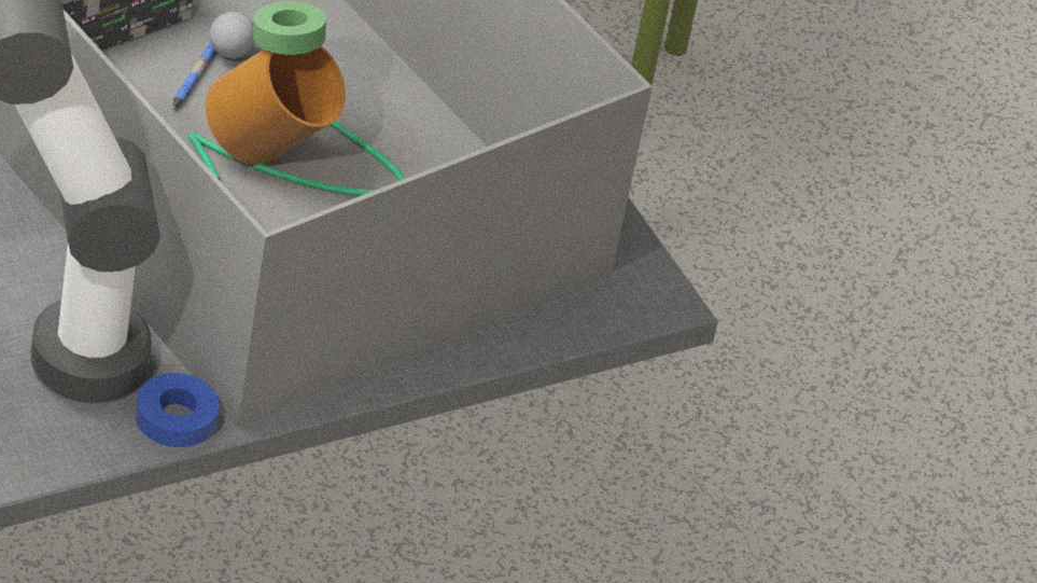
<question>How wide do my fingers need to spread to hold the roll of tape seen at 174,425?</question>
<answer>0.07 meters.</answer>
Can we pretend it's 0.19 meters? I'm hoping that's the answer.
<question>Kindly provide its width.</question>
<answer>0.07 meters.</answer>
